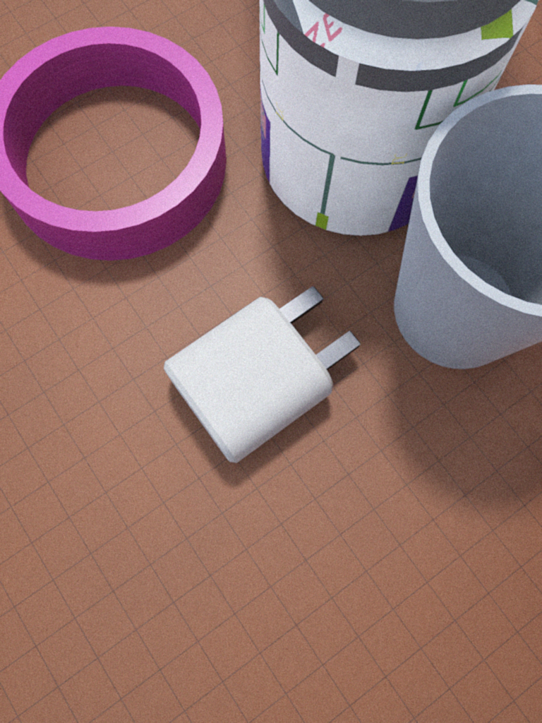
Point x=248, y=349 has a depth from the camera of 213 millimeters.
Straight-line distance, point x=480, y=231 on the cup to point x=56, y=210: 157 millimeters.
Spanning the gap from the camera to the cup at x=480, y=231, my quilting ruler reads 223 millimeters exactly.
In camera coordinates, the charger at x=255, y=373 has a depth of 205 millimeters.
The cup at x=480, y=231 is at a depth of 223 millimeters.
